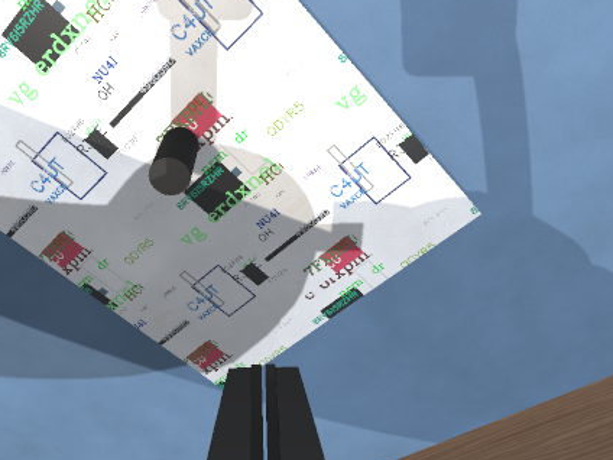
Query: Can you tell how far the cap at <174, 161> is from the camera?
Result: 17 centimeters
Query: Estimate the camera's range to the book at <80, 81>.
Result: 19 centimeters
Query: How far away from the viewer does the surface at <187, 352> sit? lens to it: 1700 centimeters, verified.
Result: That 1700 centimeters doesn't fit this picture. I'd estimate 26 centimeters.
